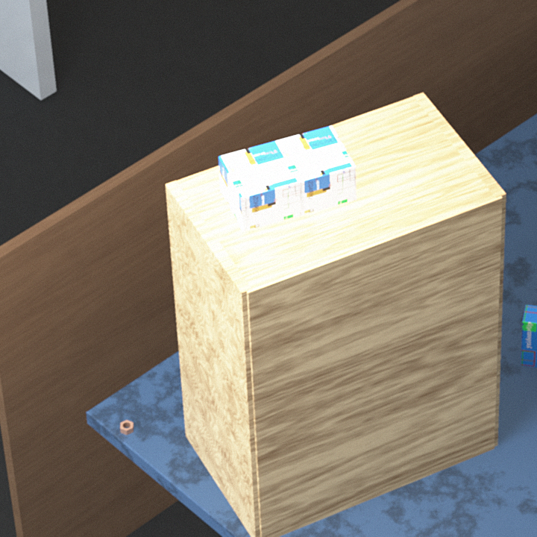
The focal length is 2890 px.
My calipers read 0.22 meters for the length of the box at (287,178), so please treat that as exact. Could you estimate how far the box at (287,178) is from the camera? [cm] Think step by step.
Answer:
True size: about 22.0 cm (from the question)
Opposite edges: (224, 196), (351, 160)
Size in pixels = sqrt((351 - 224)^2 + (196 - 160)^2) = 132 px
Depth = focal length * true size / size in pixels = 2890 * 22.0 / 132 = 481.7 cm
